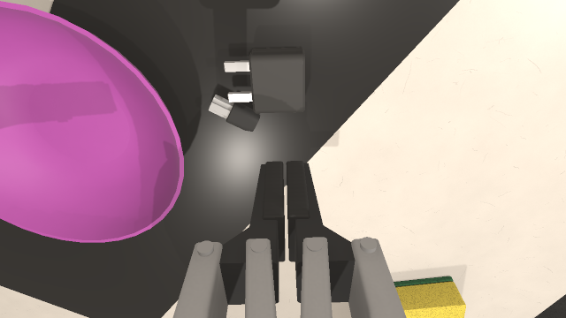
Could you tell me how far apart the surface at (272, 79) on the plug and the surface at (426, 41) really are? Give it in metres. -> 0.11
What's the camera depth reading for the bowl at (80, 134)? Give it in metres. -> 0.26
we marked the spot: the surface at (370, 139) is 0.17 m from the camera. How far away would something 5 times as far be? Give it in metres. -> 0.85
